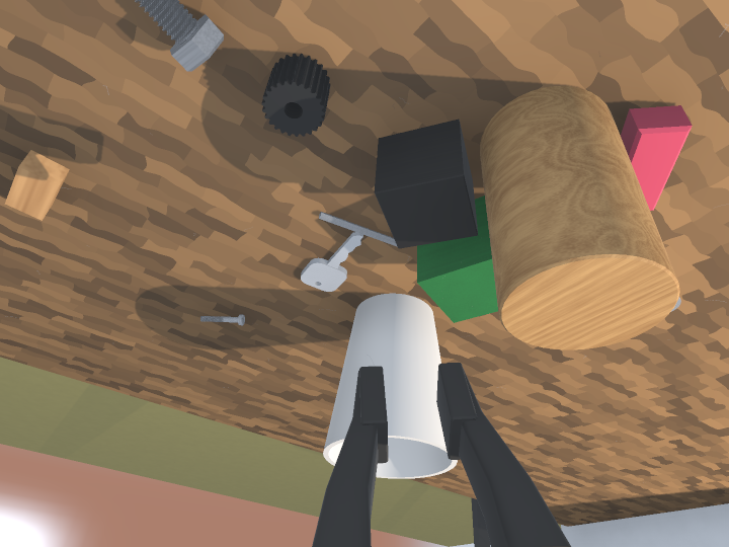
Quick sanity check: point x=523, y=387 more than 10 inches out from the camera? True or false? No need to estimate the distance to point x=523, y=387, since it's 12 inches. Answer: true
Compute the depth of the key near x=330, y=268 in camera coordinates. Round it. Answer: around 9 inches
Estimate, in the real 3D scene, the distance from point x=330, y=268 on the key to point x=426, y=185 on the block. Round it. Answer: around 3 inches
